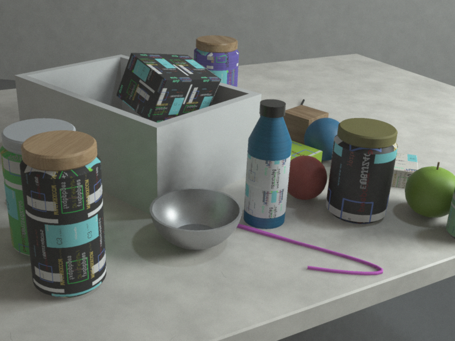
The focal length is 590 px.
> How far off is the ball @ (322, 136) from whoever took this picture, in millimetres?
About 882 mm.
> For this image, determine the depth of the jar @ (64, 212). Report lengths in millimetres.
About 534 mm.
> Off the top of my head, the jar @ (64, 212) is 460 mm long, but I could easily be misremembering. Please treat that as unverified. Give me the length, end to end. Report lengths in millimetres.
About 163 mm.
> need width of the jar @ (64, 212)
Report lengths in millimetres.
About 71 mm.
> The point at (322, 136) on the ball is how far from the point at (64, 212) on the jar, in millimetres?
About 463 mm.
